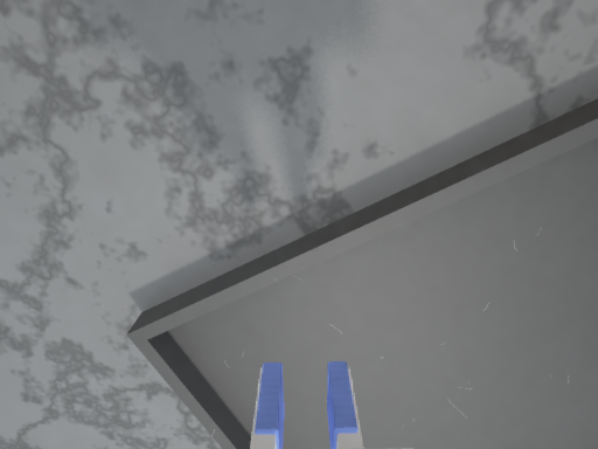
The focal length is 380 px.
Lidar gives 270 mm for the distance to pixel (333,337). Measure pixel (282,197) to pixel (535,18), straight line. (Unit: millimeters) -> I get 164 mm.
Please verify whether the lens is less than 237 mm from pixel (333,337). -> no
